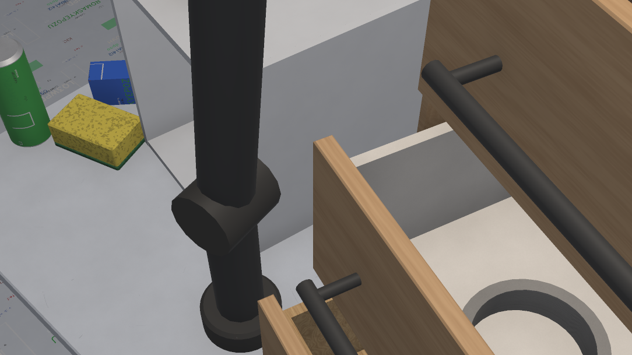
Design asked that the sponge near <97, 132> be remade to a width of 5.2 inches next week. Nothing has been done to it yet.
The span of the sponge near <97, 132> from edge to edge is 2.8 inches.
